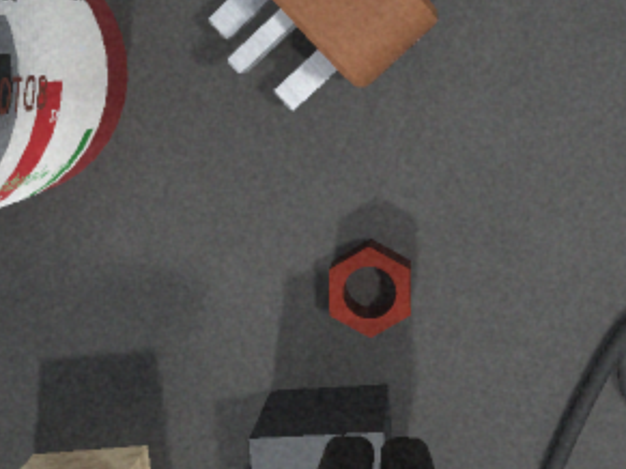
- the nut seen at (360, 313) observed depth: 23 cm
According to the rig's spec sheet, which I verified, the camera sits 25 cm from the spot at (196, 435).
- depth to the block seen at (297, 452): 22 cm
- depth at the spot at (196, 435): 25 cm
